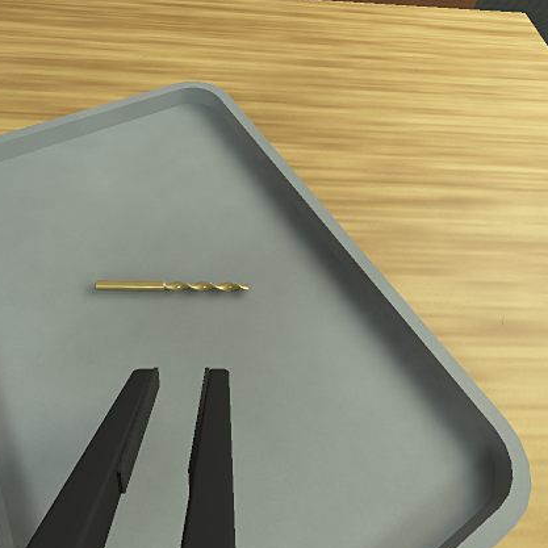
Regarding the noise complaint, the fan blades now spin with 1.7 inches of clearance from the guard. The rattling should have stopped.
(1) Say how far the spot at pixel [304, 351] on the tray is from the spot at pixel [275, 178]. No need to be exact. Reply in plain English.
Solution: About 3 inches apart.
